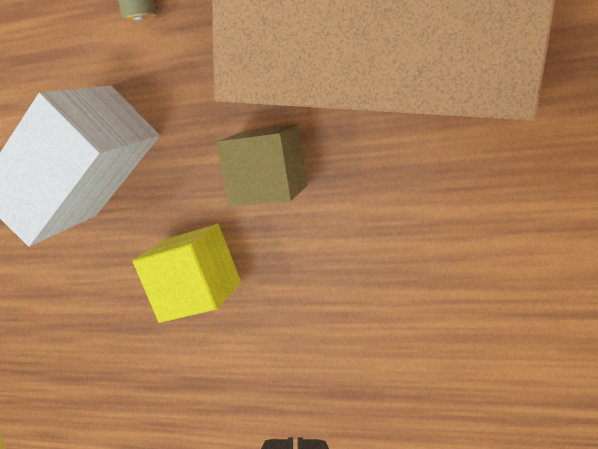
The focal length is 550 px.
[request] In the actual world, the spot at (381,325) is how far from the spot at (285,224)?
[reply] 63 millimetres
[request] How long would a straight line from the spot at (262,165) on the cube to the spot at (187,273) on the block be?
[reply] 58 millimetres
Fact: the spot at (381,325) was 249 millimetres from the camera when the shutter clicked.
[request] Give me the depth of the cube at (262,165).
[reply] 212 millimetres
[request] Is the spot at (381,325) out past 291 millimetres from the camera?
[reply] No
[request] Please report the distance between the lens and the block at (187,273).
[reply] 231 millimetres
